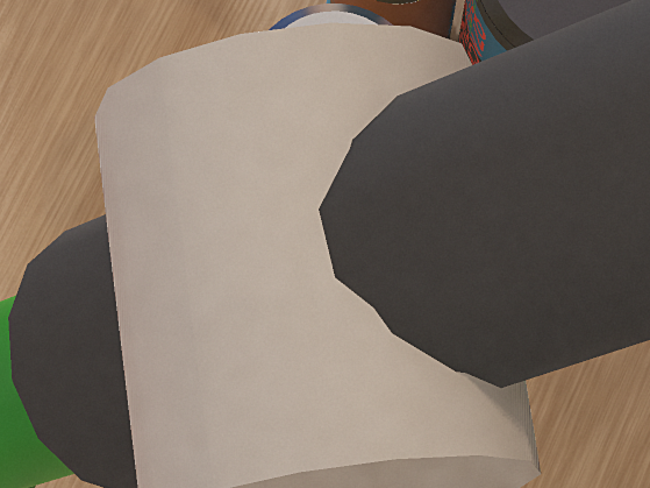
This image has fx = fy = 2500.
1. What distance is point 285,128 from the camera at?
About 52.3 centimetres.
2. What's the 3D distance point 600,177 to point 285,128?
~7.5 centimetres
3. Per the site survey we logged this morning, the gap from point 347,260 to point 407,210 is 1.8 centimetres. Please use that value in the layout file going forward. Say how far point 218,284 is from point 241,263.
Straight line: 0.7 centimetres.
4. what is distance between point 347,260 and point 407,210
Based on your figure, 1.8 centimetres.
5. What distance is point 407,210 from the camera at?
That's 51.8 centimetres.
